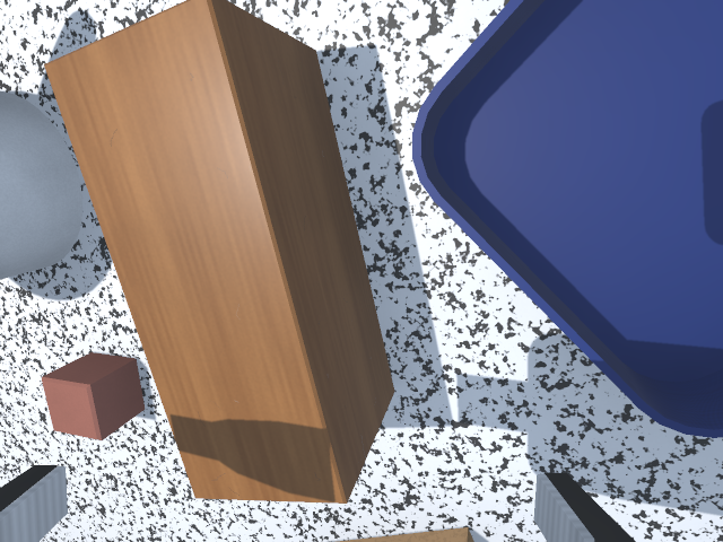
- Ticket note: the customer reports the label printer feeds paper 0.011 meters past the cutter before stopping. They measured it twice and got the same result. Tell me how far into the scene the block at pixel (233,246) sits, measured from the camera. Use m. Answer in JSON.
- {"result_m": 0.096}
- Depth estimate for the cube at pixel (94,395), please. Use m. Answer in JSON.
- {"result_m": 0.17}
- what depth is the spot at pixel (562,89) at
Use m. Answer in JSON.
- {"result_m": 0.115}
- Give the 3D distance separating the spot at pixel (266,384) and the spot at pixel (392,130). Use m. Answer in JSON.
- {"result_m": 0.083}
